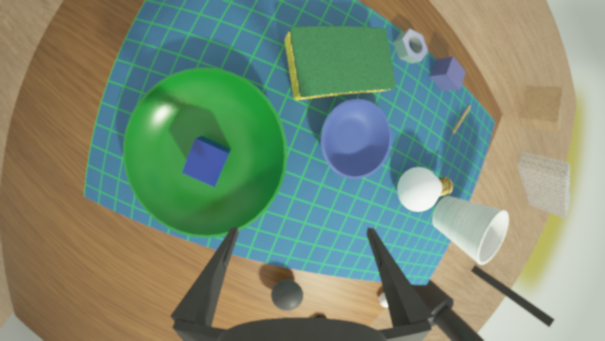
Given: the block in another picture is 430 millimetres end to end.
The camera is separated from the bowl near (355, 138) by 265 millimetres.
